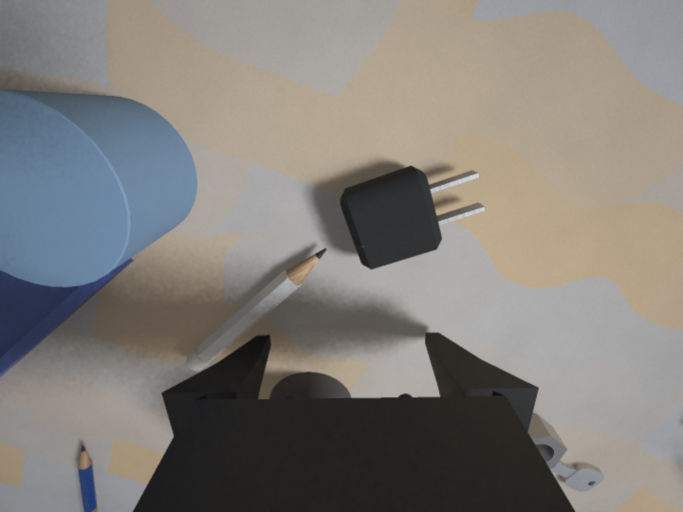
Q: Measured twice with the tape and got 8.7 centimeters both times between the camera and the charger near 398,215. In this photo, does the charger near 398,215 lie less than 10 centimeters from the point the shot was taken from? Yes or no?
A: Yes
